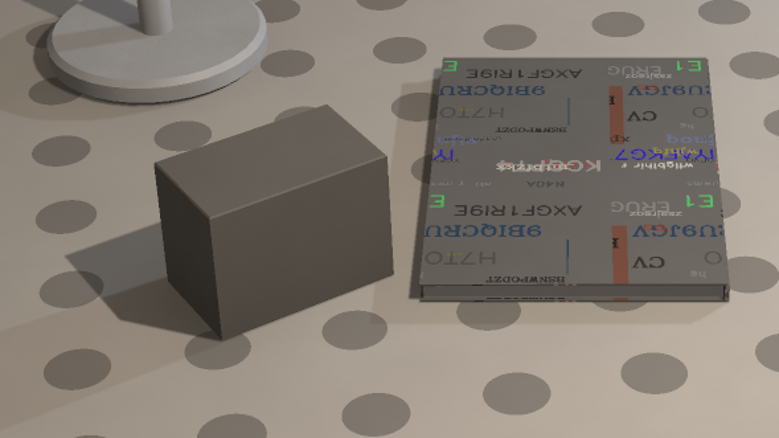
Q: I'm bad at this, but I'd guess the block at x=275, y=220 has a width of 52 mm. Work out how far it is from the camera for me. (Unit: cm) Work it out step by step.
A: Physical size ≈ 10.1 cm
Edge pixels: (165, 259), (388, 183)
Apparent size = √((388 − 165)² + (259 − 183)²) = 236 px
Focal length ≈ 2240 px
Distance from the camera = focal length × physical size ÷ apparent size = 2240 × 10.1 ÷ 236 = 95.9 cm
